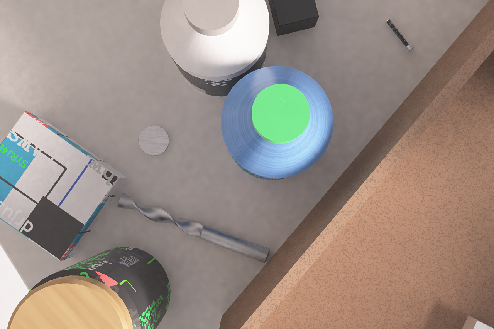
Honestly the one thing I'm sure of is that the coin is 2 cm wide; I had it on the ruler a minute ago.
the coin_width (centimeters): 2
